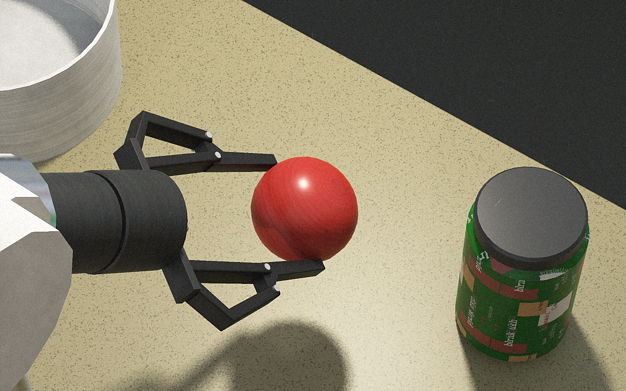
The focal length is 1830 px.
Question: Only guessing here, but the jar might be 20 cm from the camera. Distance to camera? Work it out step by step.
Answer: Real span ≈ 7.8 cm
Edge pixels: (462, 252), (580, 275)
Apparent span = sqrt((580 - 462)^2 + (275 - 252)^2) = 120 px
Depth = focal length * real span / apparent span = 1830 * 7.8 / 120 = 119.0 cm
